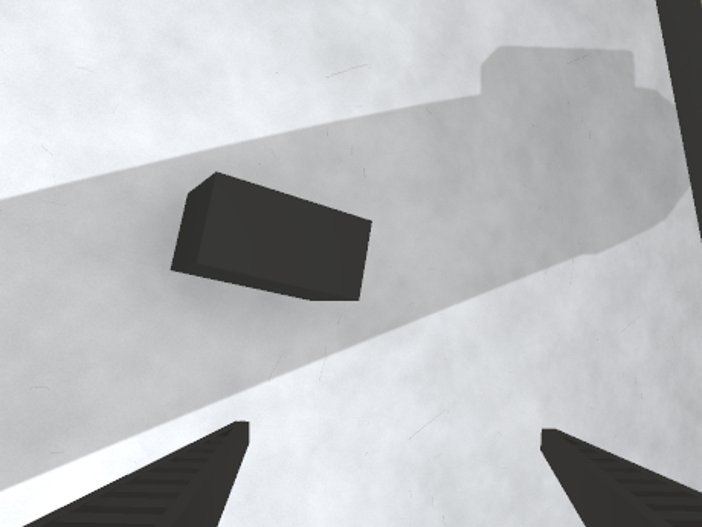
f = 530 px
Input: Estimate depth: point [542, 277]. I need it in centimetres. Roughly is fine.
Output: Around 42 centimetres.
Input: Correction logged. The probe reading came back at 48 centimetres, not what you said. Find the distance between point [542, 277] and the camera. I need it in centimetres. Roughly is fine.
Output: 48 centimetres.
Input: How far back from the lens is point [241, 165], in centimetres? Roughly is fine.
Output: Around 35 centimetres.
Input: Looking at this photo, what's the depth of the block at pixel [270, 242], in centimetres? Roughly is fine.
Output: Around 28 centimetres.
